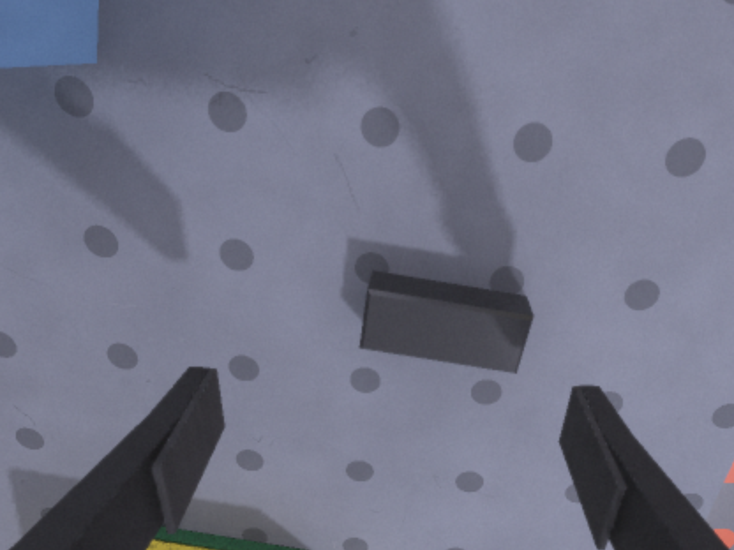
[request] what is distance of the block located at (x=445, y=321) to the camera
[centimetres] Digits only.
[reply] 15
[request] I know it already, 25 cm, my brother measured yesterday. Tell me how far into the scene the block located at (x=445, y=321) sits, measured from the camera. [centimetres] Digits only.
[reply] 25
